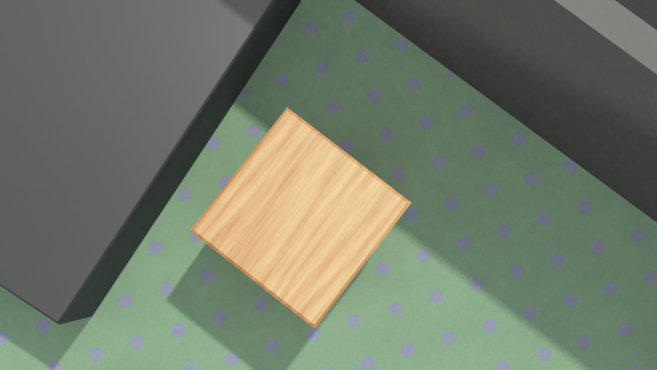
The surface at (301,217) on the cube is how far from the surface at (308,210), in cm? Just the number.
0.4
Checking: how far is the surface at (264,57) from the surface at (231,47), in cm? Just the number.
4.5
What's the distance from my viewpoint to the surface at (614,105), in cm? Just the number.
26.2
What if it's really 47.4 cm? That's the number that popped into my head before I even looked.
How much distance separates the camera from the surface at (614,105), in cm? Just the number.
26.2
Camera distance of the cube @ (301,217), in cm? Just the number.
28.5
